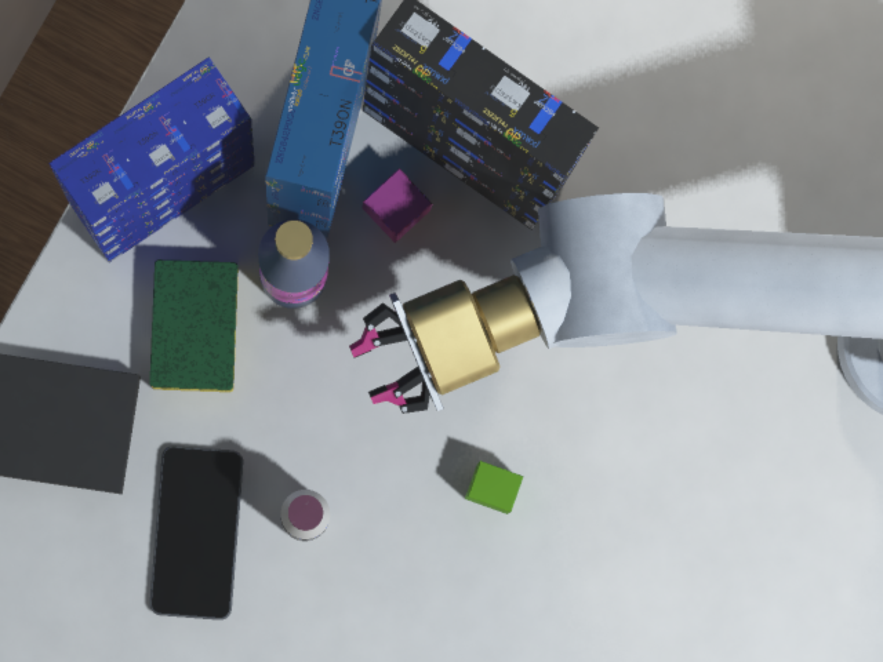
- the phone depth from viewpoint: 2.44 meters
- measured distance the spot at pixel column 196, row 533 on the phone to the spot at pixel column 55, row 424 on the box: 0.16 meters
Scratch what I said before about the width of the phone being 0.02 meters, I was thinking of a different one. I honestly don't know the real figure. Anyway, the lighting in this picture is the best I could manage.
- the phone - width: 0.07 meters
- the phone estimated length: 0.15 meters
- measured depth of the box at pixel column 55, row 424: 2.43 meters
